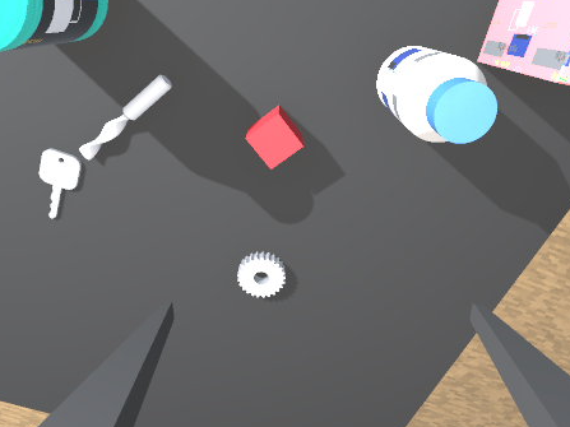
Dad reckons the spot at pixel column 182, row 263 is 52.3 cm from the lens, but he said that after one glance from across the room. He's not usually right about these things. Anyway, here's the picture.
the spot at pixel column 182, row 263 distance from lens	34.8 cm
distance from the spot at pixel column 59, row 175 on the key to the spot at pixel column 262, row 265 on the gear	17 cm
